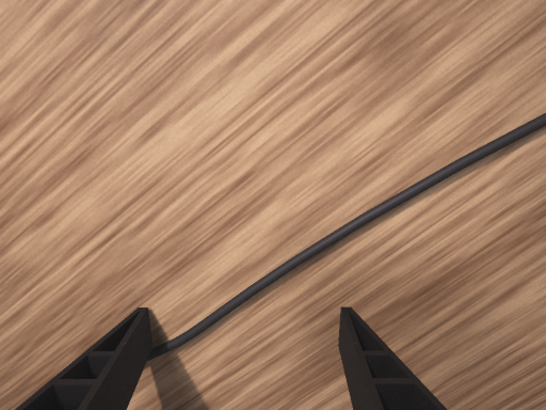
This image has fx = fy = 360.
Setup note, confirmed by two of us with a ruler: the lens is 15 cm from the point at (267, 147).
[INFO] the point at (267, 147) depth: 15 cm
